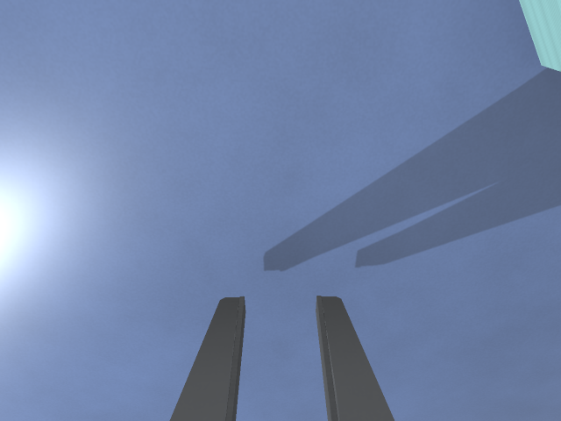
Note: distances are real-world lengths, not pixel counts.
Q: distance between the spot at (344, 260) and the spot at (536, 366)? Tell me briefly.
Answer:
10.6 cm or so.
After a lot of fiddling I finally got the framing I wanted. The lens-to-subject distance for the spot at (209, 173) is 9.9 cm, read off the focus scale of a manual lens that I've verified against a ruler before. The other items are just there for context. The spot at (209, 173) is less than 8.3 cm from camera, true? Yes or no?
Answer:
No.
